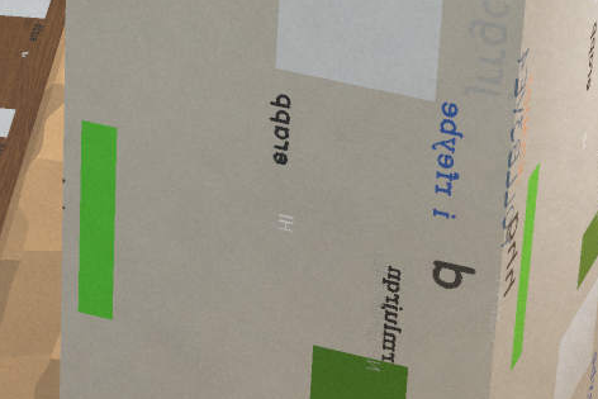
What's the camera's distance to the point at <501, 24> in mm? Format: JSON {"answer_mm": 426}
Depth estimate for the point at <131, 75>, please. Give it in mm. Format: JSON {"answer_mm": 449}
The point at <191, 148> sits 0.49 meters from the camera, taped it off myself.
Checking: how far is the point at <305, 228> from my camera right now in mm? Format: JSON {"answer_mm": 489}
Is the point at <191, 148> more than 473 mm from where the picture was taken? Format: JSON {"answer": true}
